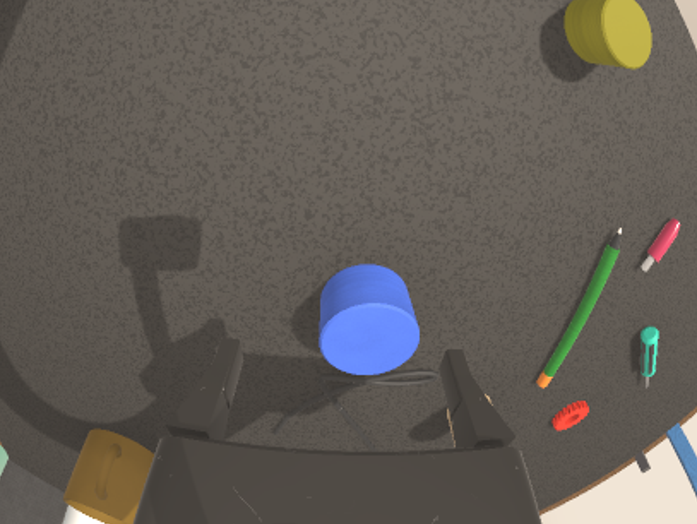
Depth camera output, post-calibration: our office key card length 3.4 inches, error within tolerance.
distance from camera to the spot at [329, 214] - 5.8 inches.
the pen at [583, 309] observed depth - 7 inches.
